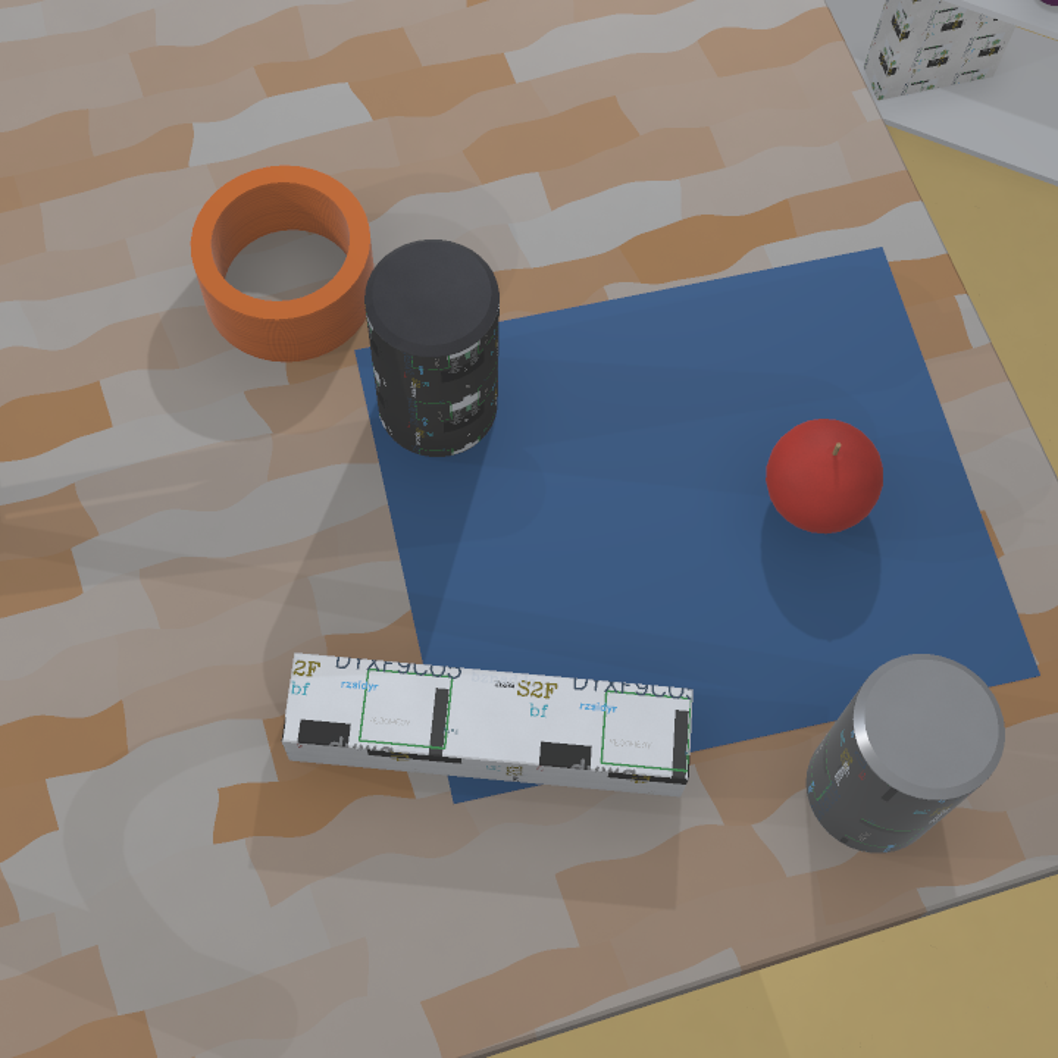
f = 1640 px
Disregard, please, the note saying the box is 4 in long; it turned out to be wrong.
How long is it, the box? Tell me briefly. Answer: Probably 8 in.
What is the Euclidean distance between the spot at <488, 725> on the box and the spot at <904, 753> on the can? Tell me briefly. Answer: About 8 in, straight-line.
